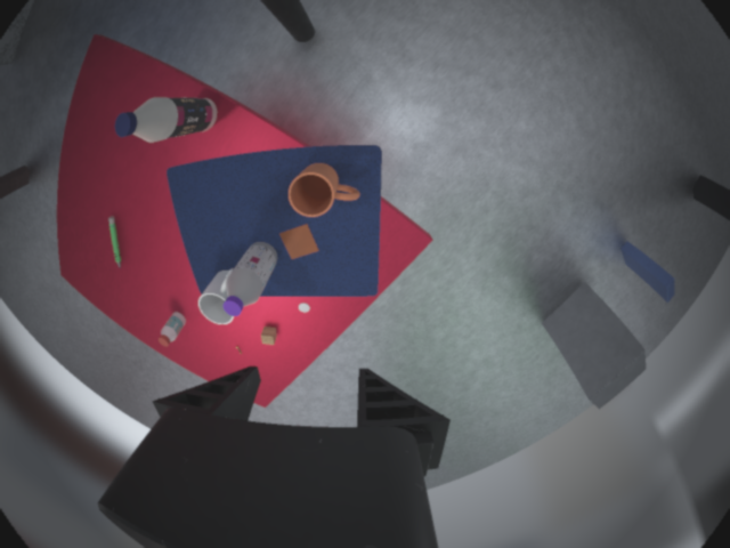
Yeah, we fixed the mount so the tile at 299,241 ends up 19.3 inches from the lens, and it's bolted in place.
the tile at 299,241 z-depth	19.3 inches.
